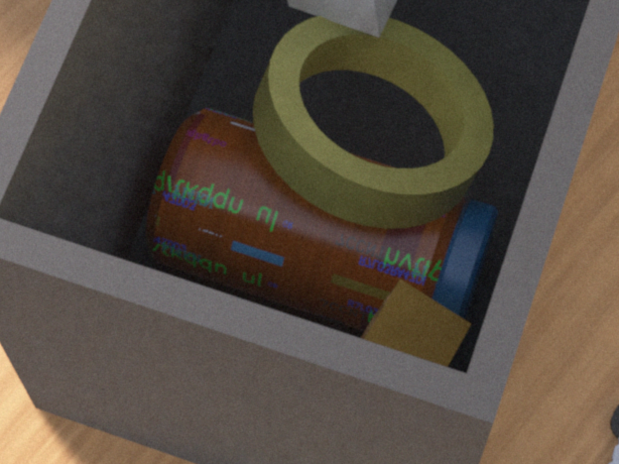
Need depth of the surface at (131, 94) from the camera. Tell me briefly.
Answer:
76 centimetres from the camera.
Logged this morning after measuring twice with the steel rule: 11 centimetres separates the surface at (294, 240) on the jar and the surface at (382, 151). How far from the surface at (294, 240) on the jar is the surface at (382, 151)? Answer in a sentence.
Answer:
I get 11 centimetres.
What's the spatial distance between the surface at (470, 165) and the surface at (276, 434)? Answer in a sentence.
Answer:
I get 14.9 centimetres.
